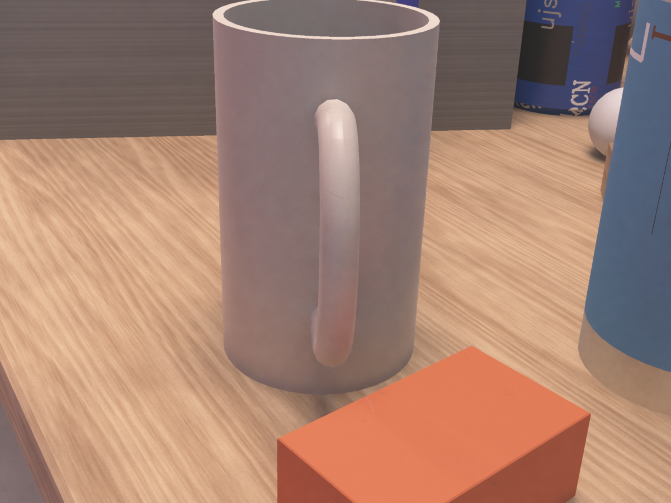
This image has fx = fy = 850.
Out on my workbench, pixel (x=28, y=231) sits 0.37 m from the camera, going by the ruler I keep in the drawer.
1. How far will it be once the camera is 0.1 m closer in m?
0.27
